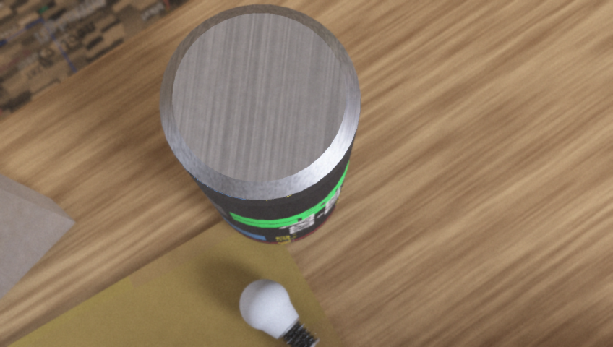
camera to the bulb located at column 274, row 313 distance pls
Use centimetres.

33.2 cm

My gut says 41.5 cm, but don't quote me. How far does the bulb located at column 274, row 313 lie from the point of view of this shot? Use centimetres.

33.2 cm

